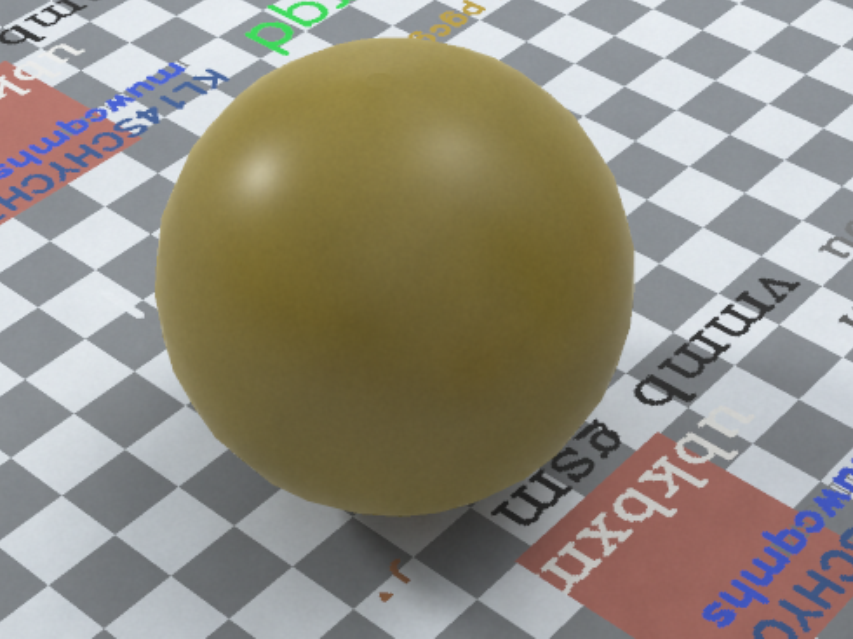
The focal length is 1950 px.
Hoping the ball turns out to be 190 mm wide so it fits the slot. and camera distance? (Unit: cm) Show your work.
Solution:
Real span: about 7.0 cm
Opposite edges: (209, 125), (580, 426)
Span in pixels = sqrt((580 - 209)^2 + (426 - 125)^2) = 478 px
Distance = focal length * real span / span in pixels = 1950 * 7.0 / 478 = 28.6 cm
